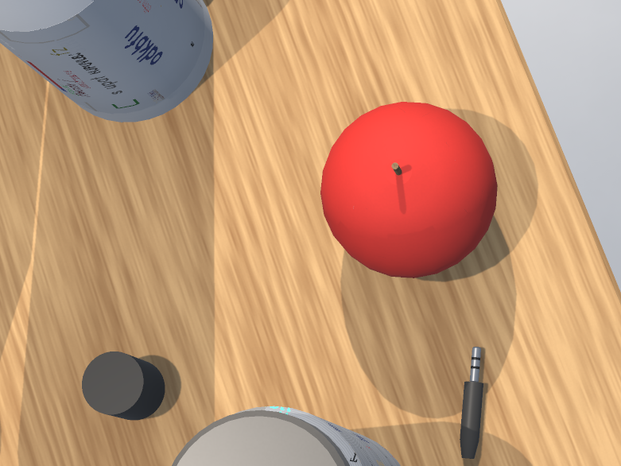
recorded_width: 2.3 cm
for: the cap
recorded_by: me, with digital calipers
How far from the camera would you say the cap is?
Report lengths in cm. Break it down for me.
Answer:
Actual span = 2.3 cm (your figure)
Opposite edges: (113, 415), (133, 356)
Apparent span = √((133 - 113)² + (415 - 356)²) = 62 px
Focal length ≈ 1650 px
Depth = focal length · actual span / apparent span = 1650 · 2.3 / 62 = 61.2 cm
